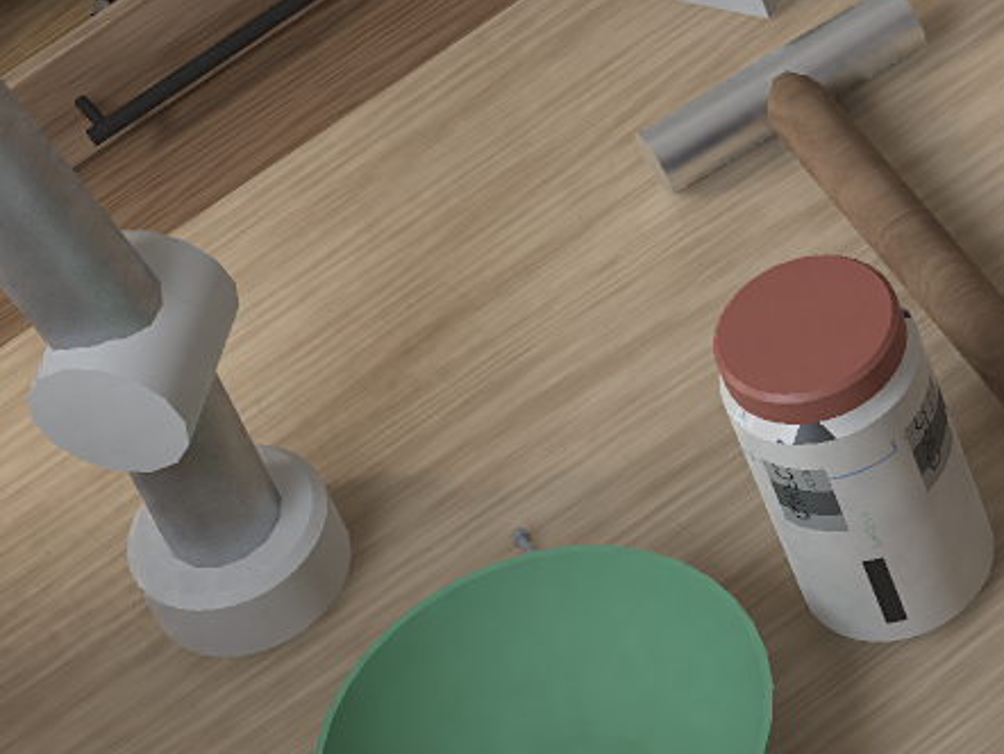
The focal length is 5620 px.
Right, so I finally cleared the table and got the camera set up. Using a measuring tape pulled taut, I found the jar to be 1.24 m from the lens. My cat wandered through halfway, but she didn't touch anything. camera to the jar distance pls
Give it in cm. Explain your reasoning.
Depth = 124.0 cm (as stated)
There's nothing to calculate: the depth is 124.0 cm.
